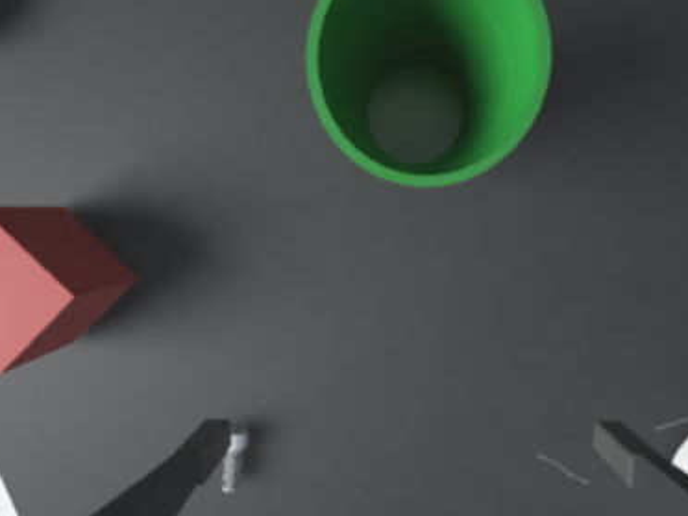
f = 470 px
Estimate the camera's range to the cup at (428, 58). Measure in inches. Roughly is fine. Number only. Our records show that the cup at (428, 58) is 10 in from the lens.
10
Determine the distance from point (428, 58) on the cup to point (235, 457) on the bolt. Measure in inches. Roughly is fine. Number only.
10
